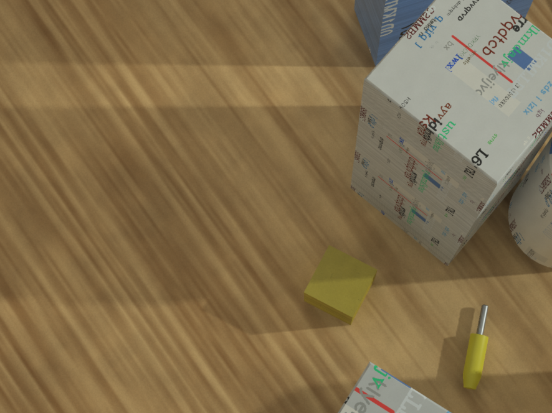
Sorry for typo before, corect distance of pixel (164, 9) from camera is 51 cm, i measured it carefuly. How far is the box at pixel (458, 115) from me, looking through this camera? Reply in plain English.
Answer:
Depth: 35.3 cm.
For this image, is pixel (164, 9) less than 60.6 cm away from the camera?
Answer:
Yes.
